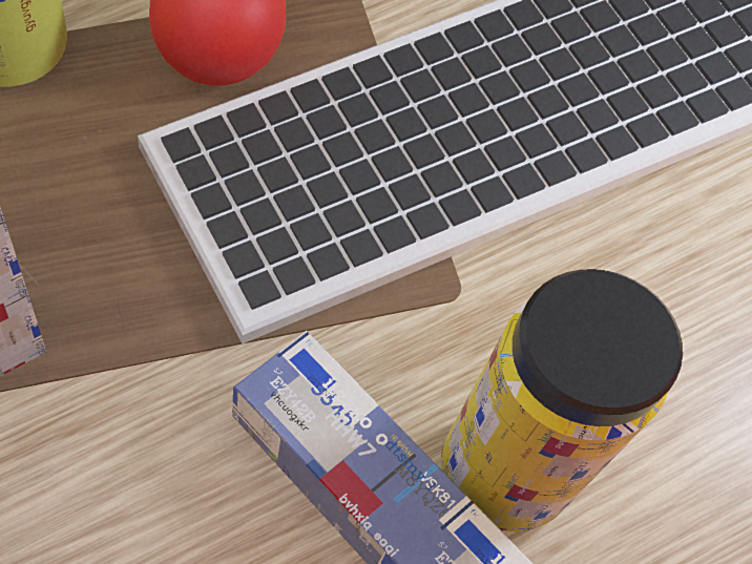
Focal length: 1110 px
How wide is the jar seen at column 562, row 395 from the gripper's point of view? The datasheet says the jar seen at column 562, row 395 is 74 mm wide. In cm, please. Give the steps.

Physical size: about 7.4 cm (given)
There's nothing to calculate: the width is 7.4 cm.
